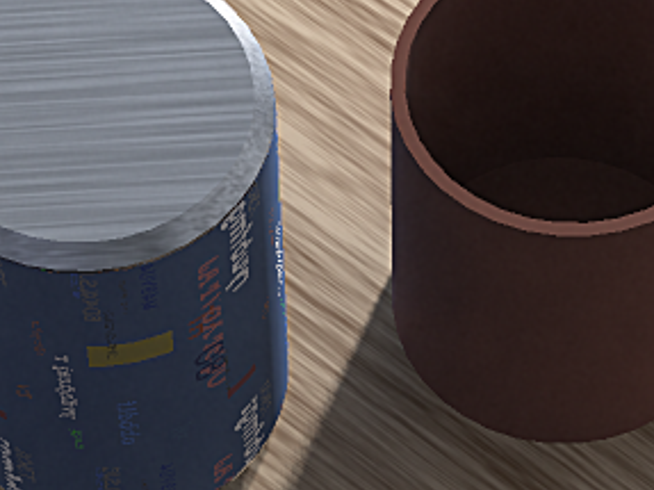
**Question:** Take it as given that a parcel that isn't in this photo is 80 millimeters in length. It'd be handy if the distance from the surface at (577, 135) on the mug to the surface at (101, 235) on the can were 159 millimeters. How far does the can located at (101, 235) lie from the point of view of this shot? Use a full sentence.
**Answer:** Measured from the camera, the can located at (101, 235) is 864 millimeters away.

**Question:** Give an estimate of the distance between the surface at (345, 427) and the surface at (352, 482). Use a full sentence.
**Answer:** The Euclidean distance from the surface at (345, 427) to the surface at (352, 482) measures 13 millimeters.

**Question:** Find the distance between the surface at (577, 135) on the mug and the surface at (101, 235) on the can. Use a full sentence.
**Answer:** The surface at (577, 135) on the mug and the surface at (101, 235) on the can are 161 millimeters apart.

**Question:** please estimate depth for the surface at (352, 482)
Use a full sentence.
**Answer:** The distance between the lens and the surface at (352, 482) is 960 millimeters.

